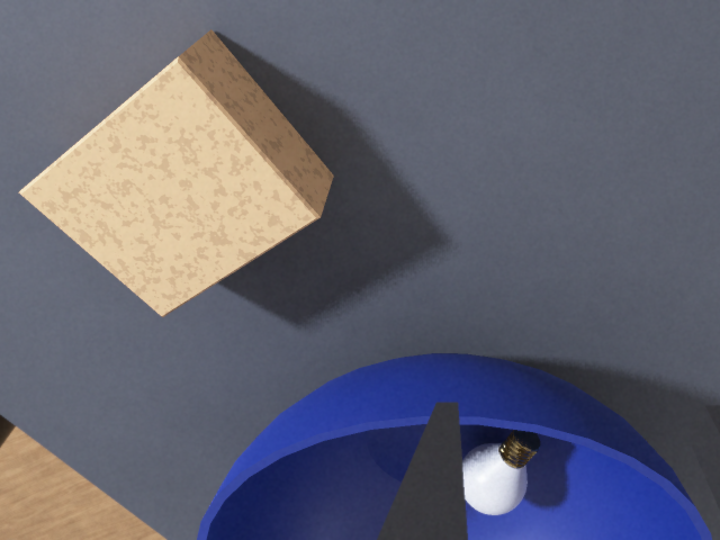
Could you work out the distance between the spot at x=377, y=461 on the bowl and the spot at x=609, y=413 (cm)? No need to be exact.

12 cm

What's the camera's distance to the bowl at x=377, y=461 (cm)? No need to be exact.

27 cm

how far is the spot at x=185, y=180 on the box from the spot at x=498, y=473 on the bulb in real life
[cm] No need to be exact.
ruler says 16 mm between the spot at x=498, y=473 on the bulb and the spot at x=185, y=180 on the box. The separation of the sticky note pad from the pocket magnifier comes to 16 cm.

It looks closer to 16 cm, so I'd double-check that 16 mm.

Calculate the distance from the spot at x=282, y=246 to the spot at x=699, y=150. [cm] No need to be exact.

14 cm

